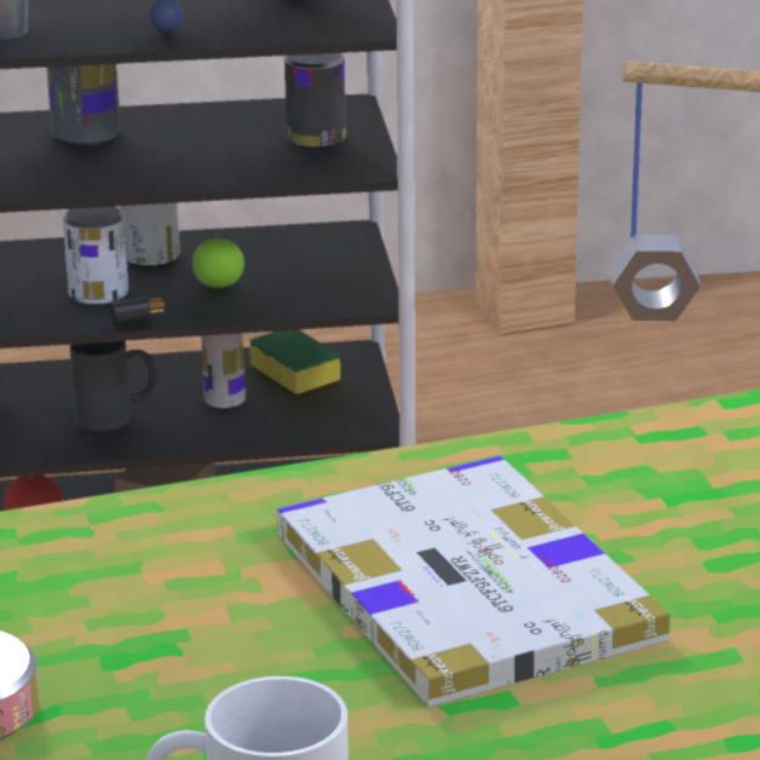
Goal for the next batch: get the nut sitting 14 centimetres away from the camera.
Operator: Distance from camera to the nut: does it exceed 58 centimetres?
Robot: Yes
